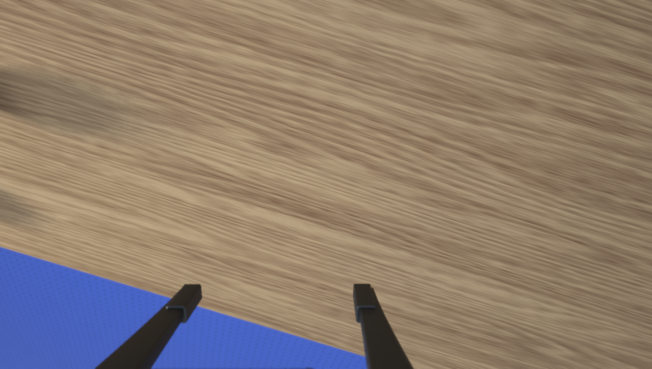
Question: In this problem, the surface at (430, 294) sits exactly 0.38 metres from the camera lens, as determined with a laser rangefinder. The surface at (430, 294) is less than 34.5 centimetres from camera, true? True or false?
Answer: False

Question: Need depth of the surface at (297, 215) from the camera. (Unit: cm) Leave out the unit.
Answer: 34.7

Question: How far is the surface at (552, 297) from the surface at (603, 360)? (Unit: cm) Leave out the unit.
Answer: 12.2

